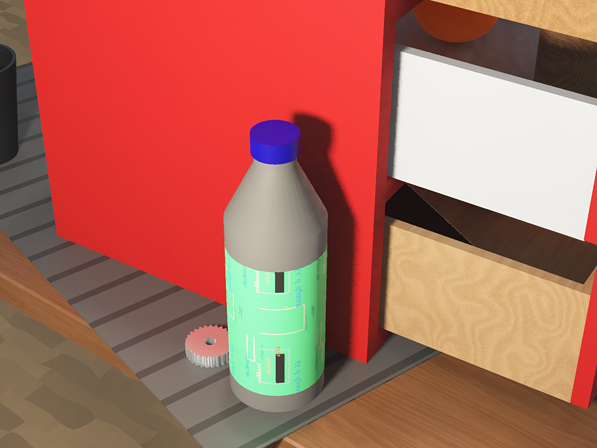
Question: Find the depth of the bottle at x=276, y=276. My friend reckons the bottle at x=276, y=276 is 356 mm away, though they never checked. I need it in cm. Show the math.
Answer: True size ≈ 6.3 cm
Opposite edges: (225, 266), (326, 266)
Size in the image = 326 - 225 = 101 px
Focal length ≈ 1160 px
Depth = focal length × true size / size in the image = 1160 × 6.3 / 101 = 72.4 cm
